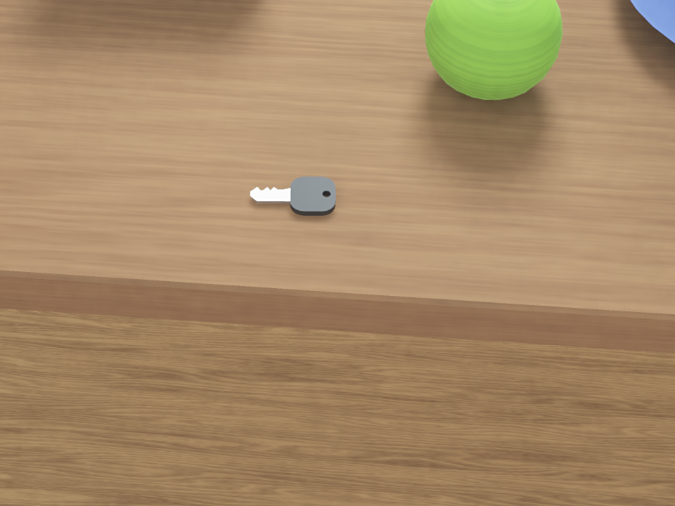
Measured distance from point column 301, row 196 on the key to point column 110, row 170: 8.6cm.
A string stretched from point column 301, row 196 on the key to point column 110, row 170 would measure 8.6cm.
